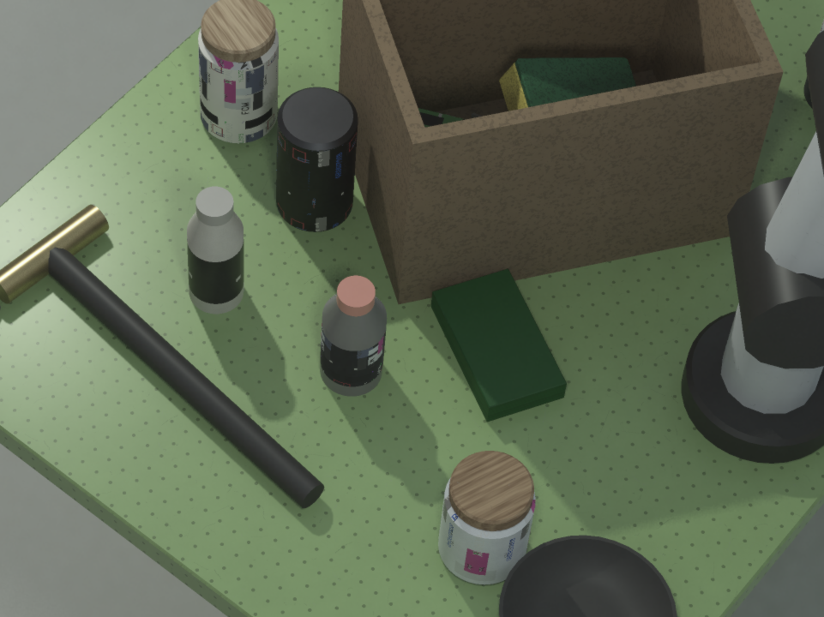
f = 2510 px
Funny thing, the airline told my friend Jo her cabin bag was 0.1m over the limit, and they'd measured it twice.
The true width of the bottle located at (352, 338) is 0.05m.
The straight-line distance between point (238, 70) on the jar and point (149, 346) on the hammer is 0.25m.
